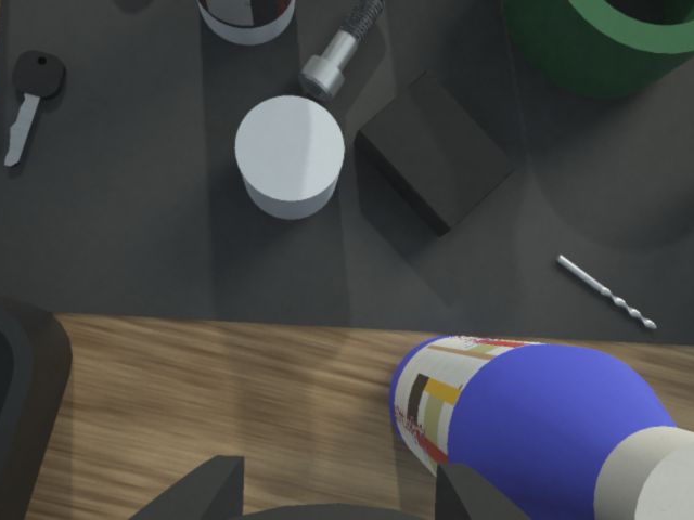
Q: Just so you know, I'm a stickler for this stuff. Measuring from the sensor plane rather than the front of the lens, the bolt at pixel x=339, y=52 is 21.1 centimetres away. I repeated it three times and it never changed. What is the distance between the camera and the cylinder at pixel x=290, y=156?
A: 18.4 centimetres
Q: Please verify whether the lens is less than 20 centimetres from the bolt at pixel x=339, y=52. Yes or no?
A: No
